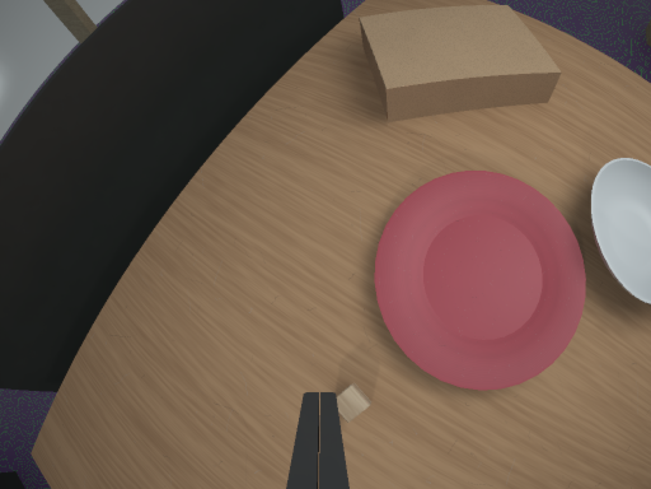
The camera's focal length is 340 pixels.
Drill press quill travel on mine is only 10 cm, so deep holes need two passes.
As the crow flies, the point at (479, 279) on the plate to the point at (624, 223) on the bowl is 22 cm.
